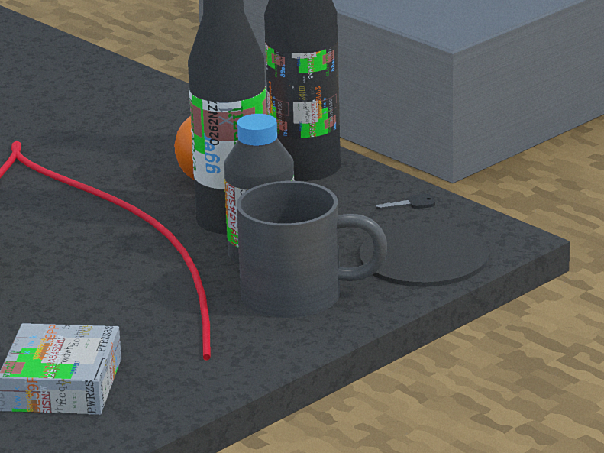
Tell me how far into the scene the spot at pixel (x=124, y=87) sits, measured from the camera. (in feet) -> 6.9 feet.
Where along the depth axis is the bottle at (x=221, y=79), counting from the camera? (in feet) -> 5.8 feet.
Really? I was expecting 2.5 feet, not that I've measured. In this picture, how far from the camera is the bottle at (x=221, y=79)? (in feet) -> 5.8 feet.
